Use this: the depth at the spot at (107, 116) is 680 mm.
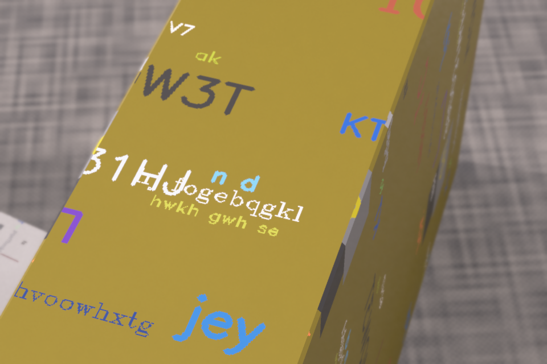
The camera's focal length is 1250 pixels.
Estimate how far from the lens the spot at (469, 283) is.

approximately 606 mm

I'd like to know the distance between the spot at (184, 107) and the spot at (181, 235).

approximately 45 mm

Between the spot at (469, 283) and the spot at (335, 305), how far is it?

approximately 292 mm

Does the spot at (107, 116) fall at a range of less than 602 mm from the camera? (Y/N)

N

